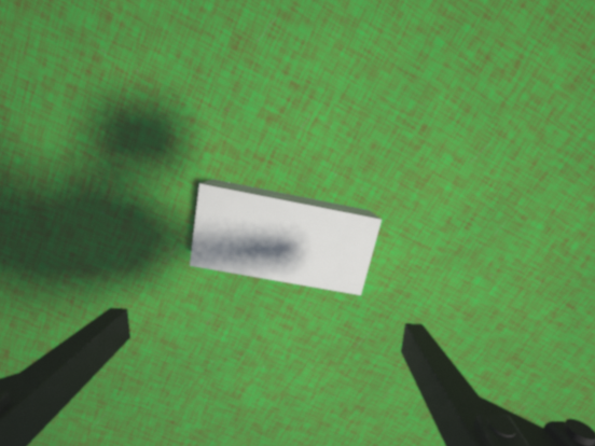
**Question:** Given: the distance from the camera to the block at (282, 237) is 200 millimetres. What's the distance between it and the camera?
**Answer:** 200 millimetres

